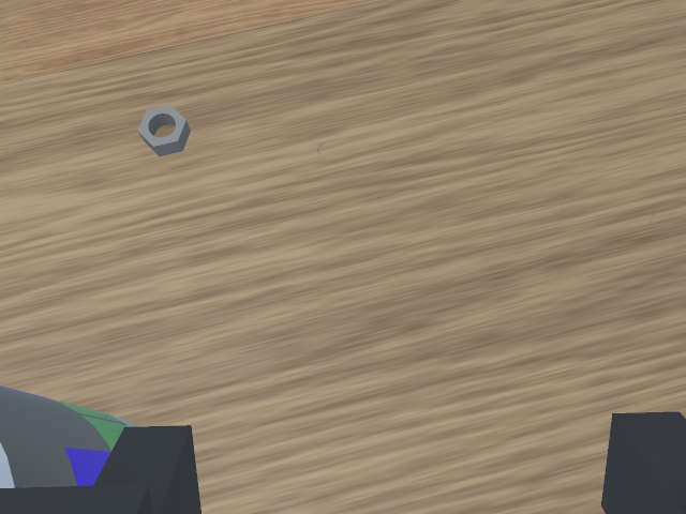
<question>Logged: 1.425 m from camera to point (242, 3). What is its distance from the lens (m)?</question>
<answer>1.425 m</answer>
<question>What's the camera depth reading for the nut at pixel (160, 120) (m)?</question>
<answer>0.272 m</answer>
